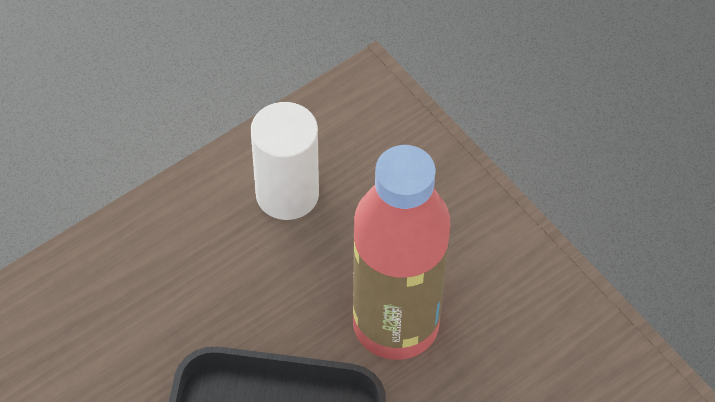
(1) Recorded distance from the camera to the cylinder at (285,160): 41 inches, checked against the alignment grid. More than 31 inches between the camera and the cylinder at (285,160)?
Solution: yes
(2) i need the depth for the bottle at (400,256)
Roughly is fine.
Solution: ~37 inches
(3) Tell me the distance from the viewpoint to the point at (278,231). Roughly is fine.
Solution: ~43 inches
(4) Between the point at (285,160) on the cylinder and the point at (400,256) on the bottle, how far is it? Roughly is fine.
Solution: ~5 inches
